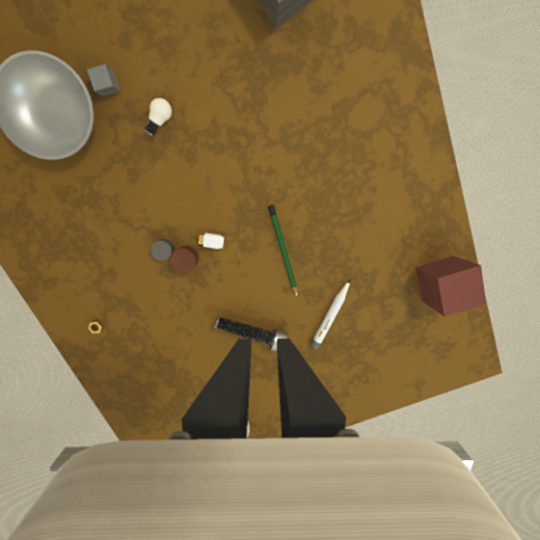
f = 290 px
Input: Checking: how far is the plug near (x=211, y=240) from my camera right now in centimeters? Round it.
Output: 36
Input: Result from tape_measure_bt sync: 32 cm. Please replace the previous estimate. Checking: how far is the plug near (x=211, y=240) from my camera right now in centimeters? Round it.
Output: 32
